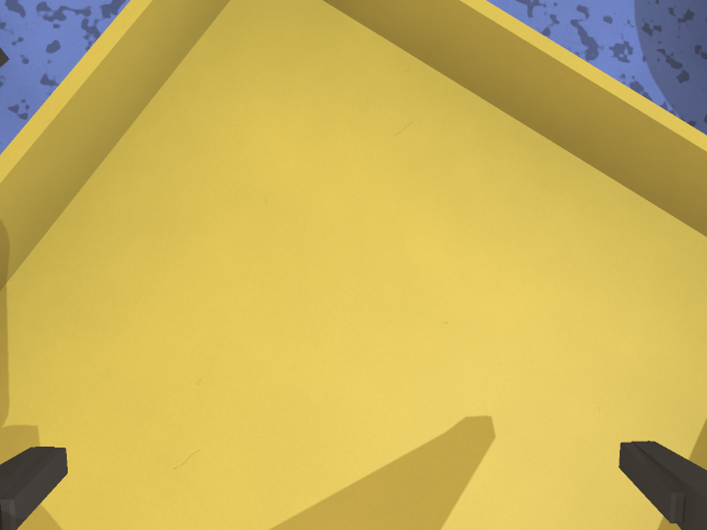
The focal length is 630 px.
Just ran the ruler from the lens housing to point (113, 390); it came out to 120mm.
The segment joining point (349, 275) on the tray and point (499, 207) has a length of 36mm.
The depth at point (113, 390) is 120mm.
